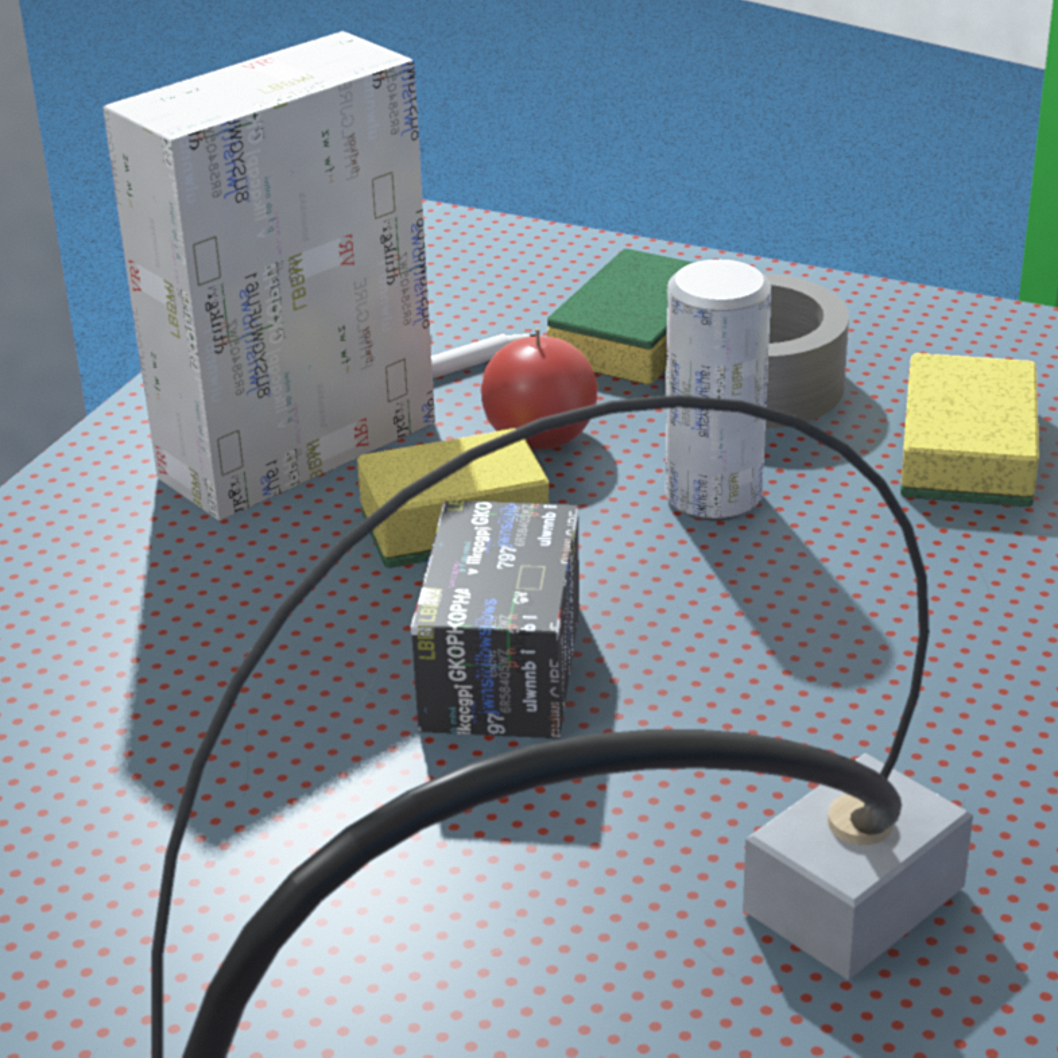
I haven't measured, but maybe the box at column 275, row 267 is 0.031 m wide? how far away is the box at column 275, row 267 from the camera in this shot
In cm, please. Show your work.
True size ≈ 16.4 cm
Edges: (130, 297), (425, 254)
Size in pixels = sqrt((425 - 130)^2 + (297 - 254)^2) = 298 px
Focal length ≈ 2080 px
Distance from the camera = focal length * true size / size in pixels = 2080 * 16.4 / 298 = 114.5 cm
